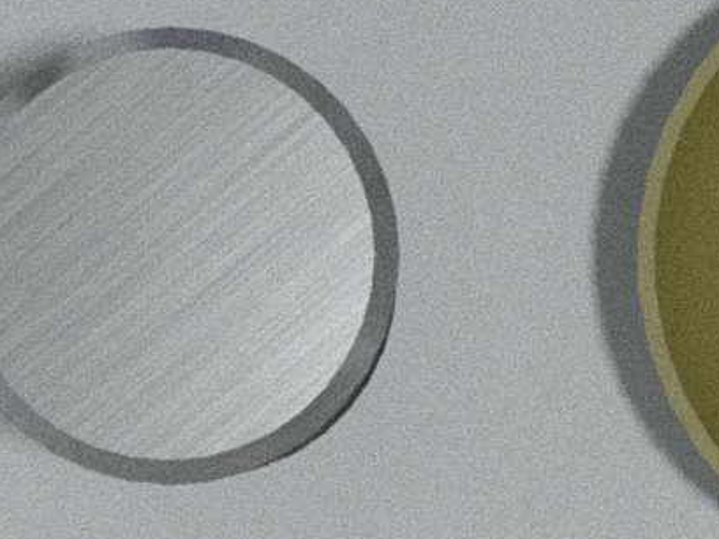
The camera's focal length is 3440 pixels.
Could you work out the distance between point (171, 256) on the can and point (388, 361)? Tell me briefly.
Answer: Roughly 116 mm in a straight line.
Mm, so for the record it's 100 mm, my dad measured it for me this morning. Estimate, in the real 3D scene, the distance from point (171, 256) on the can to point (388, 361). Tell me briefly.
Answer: It comes to 100 mm.
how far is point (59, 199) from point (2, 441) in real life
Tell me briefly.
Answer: 102 mm
